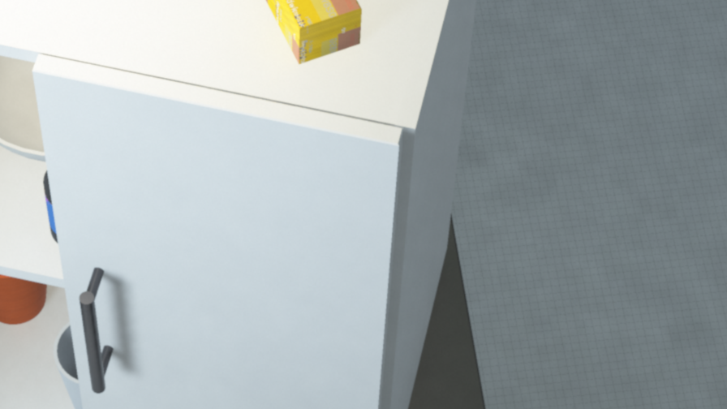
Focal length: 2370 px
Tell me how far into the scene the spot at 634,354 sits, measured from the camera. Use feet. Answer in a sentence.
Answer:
Its depth is about 10.5 feet.
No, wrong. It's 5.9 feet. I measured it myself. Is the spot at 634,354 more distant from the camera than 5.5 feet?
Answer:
Yes
